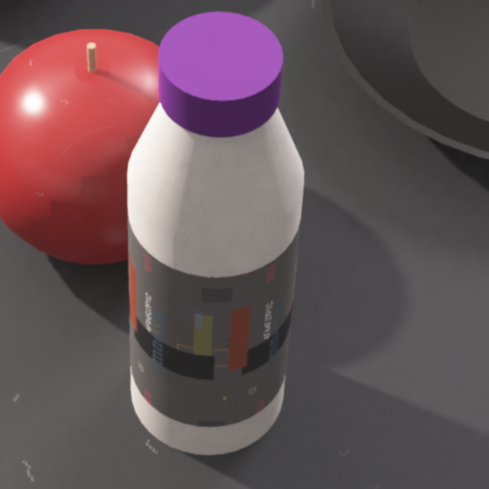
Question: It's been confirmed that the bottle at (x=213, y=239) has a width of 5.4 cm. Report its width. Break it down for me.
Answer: Real size ~ 5.4 cm (from the question)
So the width is 5.4 cm.
